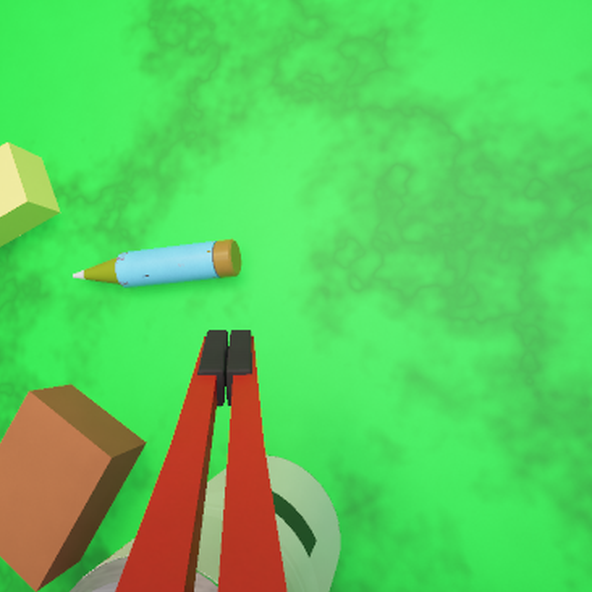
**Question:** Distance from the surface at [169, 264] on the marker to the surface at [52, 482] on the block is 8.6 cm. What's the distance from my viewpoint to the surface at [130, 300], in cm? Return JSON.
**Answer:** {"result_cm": 20}

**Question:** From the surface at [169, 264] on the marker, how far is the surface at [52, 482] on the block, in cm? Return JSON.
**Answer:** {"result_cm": 8.6}

